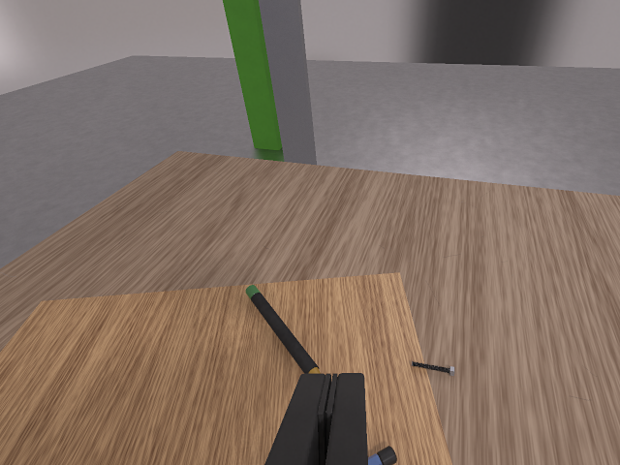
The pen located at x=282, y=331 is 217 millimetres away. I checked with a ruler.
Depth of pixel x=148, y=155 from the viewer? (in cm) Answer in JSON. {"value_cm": 185.6}
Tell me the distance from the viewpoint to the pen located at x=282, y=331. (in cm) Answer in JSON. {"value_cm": 21.7}
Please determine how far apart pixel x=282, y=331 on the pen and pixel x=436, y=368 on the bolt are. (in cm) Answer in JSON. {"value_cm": 9.3}
